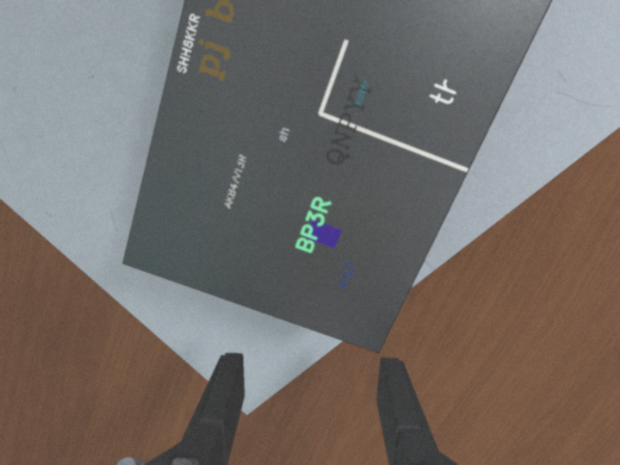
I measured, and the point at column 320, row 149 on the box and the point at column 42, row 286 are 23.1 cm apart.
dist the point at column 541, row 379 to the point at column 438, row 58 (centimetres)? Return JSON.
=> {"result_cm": 23.8}
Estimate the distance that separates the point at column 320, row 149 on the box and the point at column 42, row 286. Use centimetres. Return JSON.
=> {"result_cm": 23.1}
